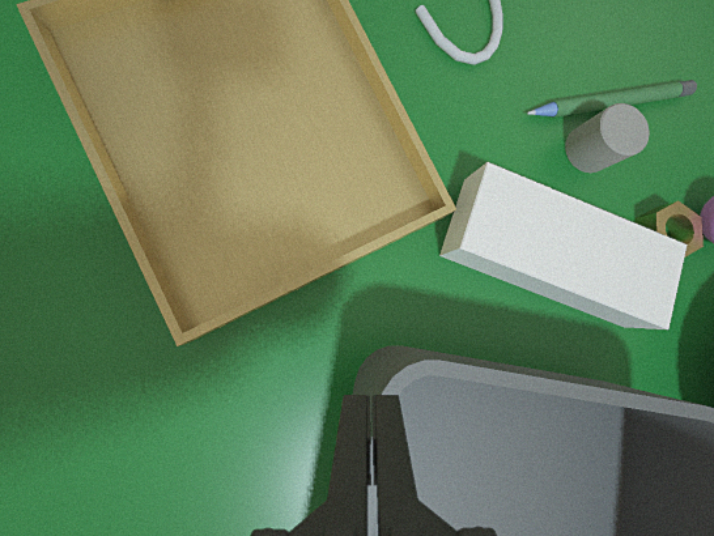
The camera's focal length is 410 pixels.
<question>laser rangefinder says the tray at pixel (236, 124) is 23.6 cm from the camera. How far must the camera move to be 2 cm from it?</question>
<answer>That would be 21.6 cm.</answer>
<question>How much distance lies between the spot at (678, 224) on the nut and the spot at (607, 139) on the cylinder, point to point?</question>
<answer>Going straight from the spot at (678, 224) on the nut to the spot at (607, 139) on the cylinder covers 8.4 cm.</answer>
